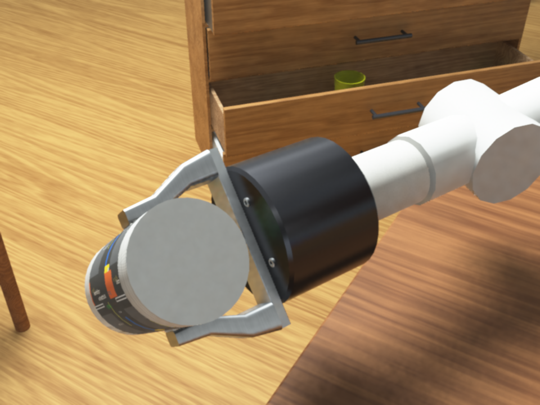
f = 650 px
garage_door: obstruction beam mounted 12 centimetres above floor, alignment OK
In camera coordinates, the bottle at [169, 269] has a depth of 26.2 centimetres.
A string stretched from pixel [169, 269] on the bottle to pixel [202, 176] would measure 8.9 centimetres.
